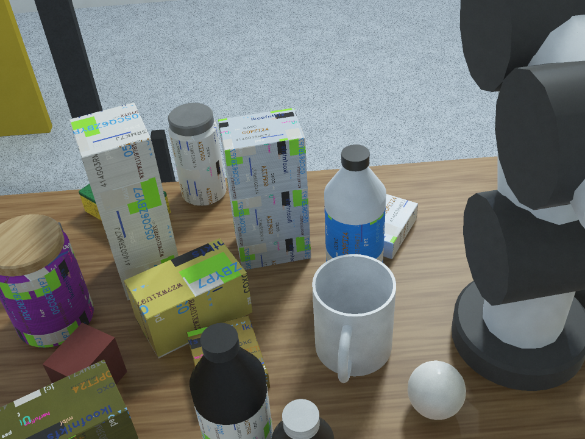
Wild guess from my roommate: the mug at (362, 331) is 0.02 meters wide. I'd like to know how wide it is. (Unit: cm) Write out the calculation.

Distance from the camera ≈ 70.2 cm
Edge pixels: (313, 320), (393, 316)
Apparent size = √((393 − 313)² + (320 − 316)²) = 80 px
Focal length ≈ 690 px
Actual size = distance from the camera × apparent size ÷ focal length = 70.2 × 80 ÷ 690 = 8.1 cm
